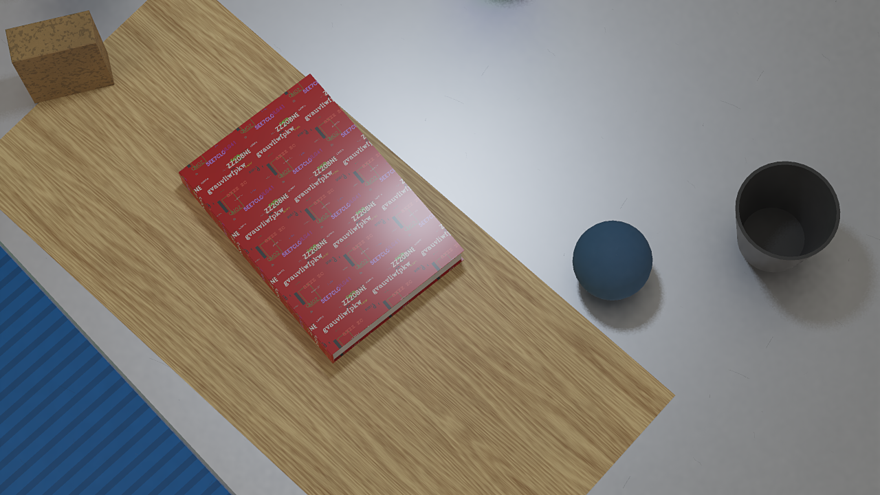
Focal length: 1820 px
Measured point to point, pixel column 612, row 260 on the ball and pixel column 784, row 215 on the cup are 0.6ft apart.
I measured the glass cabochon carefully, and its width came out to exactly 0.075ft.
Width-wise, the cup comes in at 0.3ft.
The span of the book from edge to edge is 0.5ft.
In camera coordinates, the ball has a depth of 4.9ft.
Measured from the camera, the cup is 5.1ft away.
